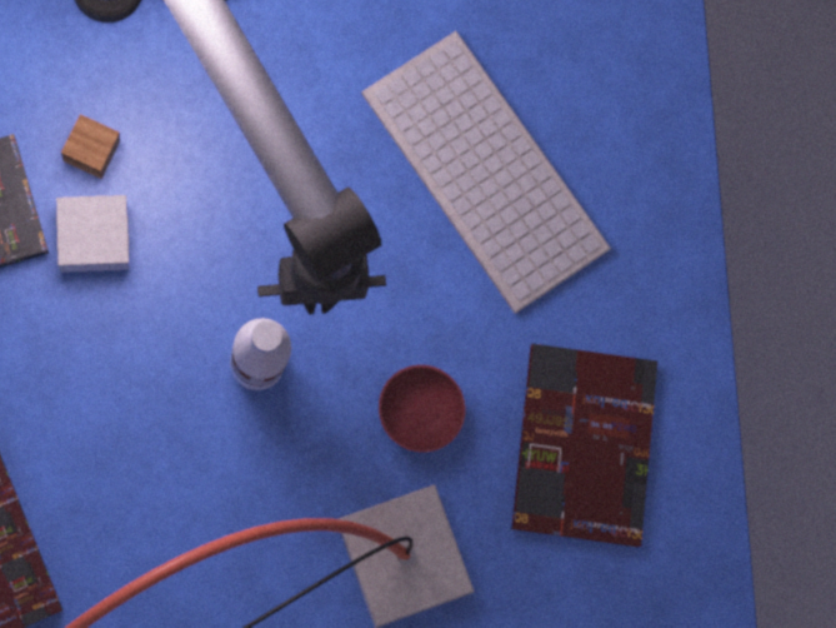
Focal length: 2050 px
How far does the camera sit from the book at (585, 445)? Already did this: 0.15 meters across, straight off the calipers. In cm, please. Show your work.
Physical size = 15.0 cm (given)
Opposite edges: (521, 438), (648, 451)
Size in pixels = sqrt((648 - 521)^2 + (451 - 438)^2) = 128 px
Distance from the camera = focal length * physical size / size in pixels = 2050 * 15.0 / 128 = 240.2 cm
